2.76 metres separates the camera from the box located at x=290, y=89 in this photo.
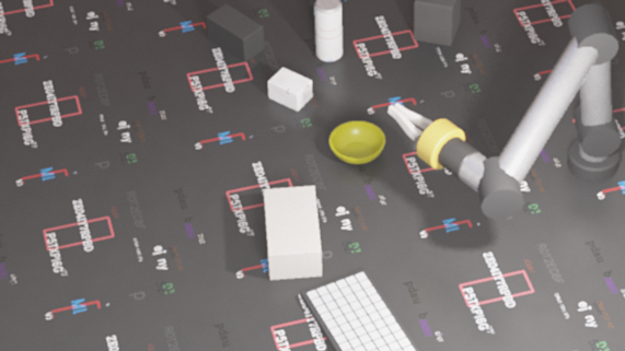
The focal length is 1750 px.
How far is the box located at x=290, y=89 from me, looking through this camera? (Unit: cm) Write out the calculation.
Distance from the camera = 276.0 cm (from the question)
No estimate is needed, so the answer is 276.0 cm.
